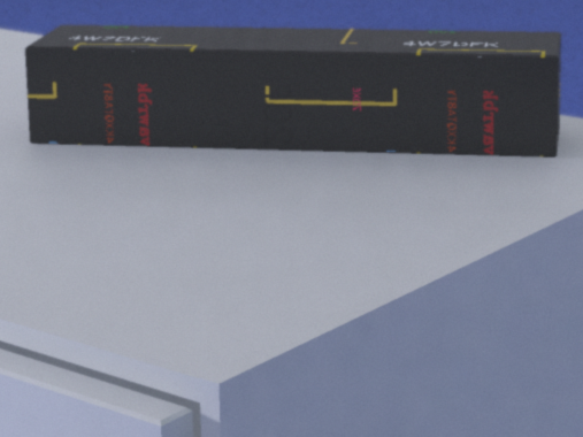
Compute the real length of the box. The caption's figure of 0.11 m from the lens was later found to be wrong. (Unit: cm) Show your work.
Depth: about 66.7 cm
Edges: (26, 86), (559, 94)
Size in pixels = sqrt((559 - 26)^2 + (94 - 86)^2) = 533 px
Focal length: about 1750 px
Real size = depth * size in pixels / focal length = 66.7 * 533 / 1750 = 20.3 cm
